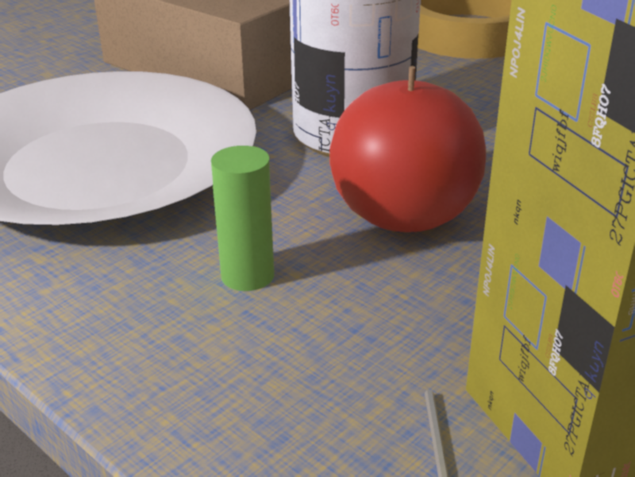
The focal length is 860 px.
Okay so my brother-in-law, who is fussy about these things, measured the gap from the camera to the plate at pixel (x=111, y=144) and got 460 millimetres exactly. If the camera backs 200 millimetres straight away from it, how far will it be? That would be 660 millimetres.
